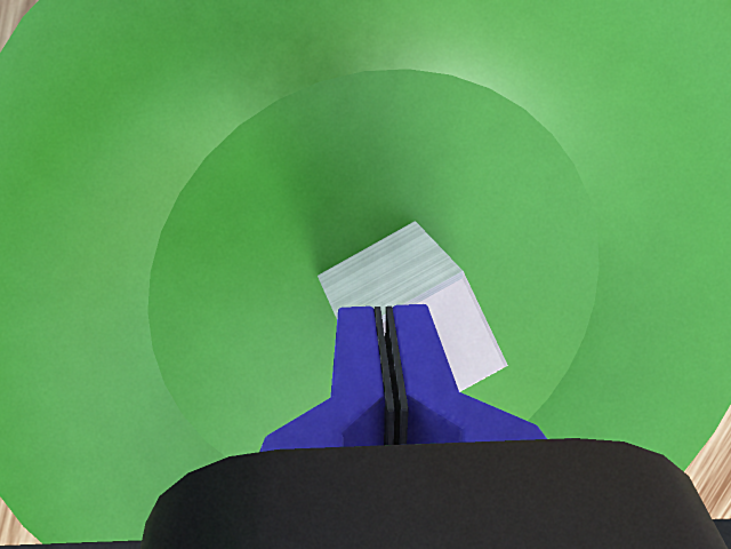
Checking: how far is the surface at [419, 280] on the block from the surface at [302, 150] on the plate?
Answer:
0.04 metres
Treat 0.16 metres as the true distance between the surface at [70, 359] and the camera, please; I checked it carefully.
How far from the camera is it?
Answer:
0.16 metres, as you mentioned.
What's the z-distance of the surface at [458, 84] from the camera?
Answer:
The depth is 0.164 metres.
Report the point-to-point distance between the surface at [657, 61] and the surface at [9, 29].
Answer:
I get 0.139 metres.
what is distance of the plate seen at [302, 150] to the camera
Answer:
0.161 metres from the camera.
